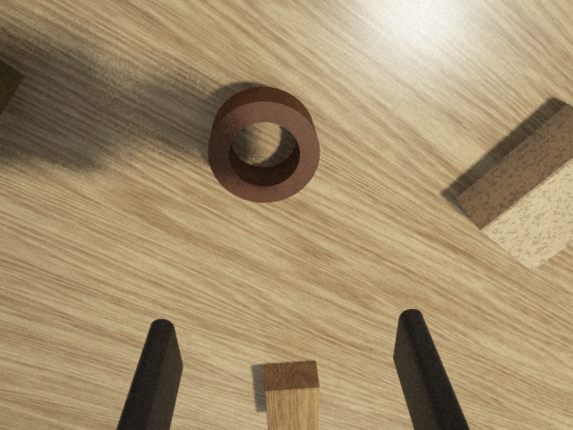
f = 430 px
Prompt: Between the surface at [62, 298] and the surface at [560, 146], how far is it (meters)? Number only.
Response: 0.281

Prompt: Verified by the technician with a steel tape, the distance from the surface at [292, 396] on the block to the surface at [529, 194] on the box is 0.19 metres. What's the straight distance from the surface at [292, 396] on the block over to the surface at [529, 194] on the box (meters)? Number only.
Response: 0.19

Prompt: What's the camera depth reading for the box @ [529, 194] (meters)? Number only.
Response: 0.193

